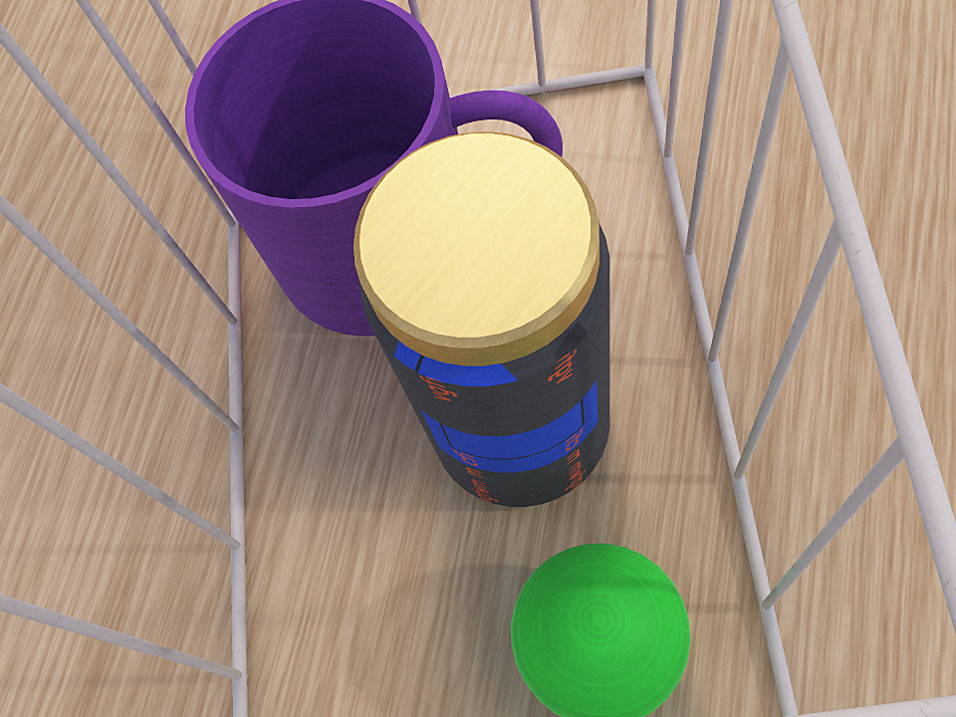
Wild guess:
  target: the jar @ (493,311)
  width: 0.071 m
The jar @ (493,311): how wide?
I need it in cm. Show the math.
Depth ≈ 26.1 cm
Edge pixels: (378, 340), (609, 300)
Size in the image = √((609 − 378)² + (340 − 300)²) = 234 px
Focal length ≈ 1010 px
True size = depth × size in the image ÷ focal length = 26.1 × 234 ÷ 1010 = 6.0 cm
